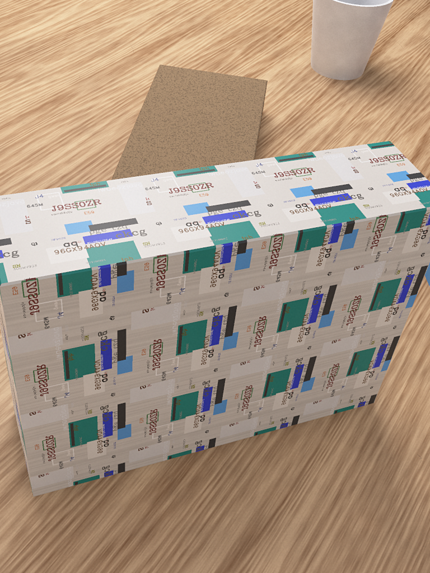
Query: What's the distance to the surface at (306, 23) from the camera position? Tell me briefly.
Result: 852 mm or so.
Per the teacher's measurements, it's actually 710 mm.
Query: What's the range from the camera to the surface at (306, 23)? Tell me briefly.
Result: That's 710 mm.
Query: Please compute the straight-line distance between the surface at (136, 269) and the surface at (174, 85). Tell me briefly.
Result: 328 mm
